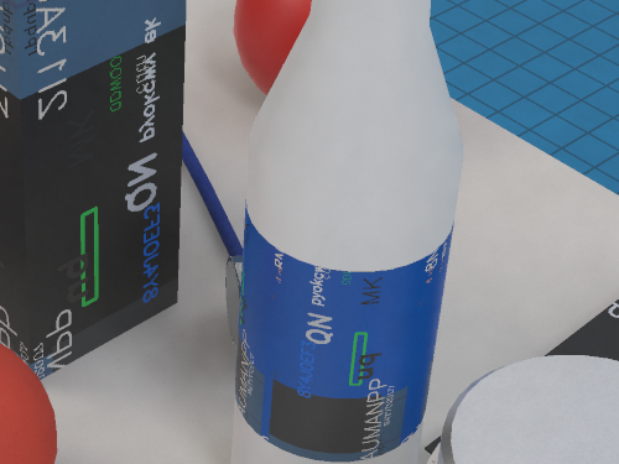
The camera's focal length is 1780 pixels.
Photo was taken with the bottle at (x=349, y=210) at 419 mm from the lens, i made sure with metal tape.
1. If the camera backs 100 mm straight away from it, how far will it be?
519 mm
